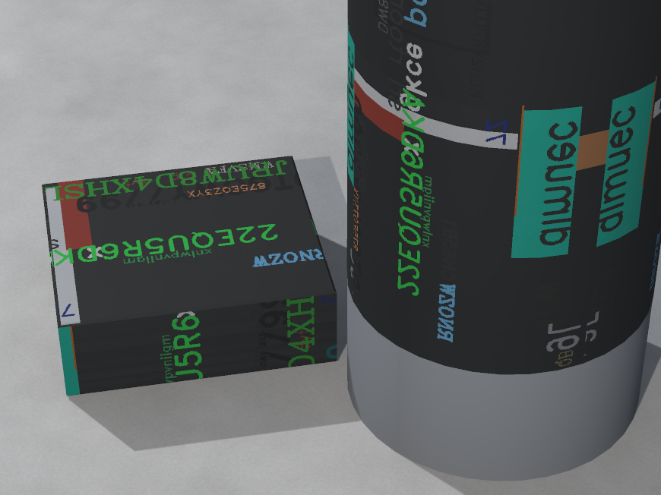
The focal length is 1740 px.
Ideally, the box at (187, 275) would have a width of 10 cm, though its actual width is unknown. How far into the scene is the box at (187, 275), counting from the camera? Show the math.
Physical size ≈ 8.3 cm
Edge pixels: (54, 290), (325, 258)
Apparent size = √((325 - 54)² + (290 - 258)²) = 273 px
Distance = focal length × physical size / apparent size = 1740 × 8.3 / 273 = 52.9 cm
